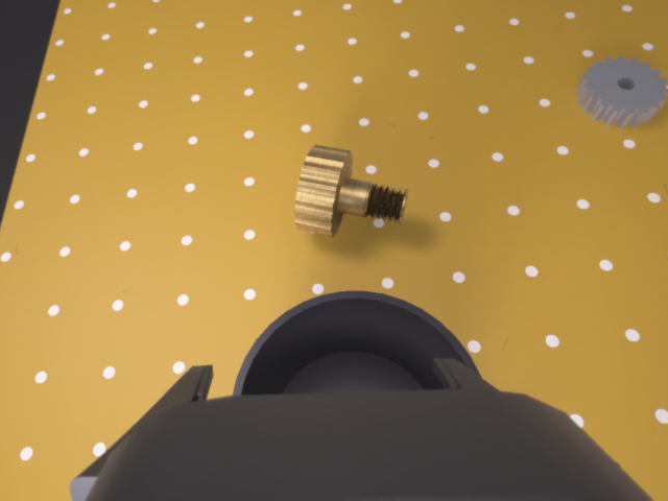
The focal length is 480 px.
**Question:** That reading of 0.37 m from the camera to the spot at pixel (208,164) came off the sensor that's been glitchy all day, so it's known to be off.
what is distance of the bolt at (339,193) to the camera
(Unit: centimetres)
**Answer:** 25.7cm

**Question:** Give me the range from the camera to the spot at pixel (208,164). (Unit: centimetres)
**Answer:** 30.9cm

